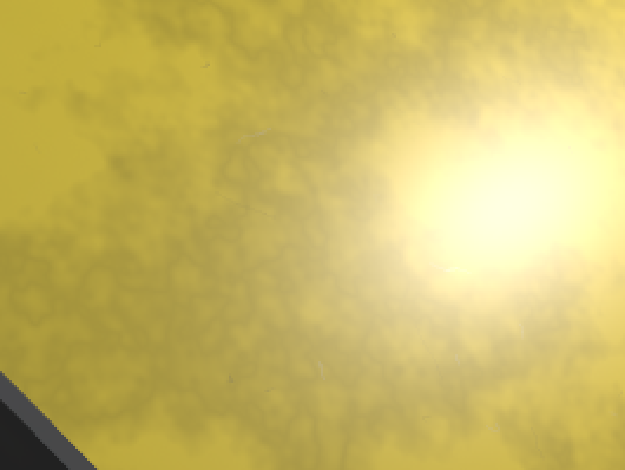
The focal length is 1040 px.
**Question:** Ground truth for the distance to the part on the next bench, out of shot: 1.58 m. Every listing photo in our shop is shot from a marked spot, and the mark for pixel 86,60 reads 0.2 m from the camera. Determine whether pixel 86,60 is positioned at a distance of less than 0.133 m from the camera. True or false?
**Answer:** False.

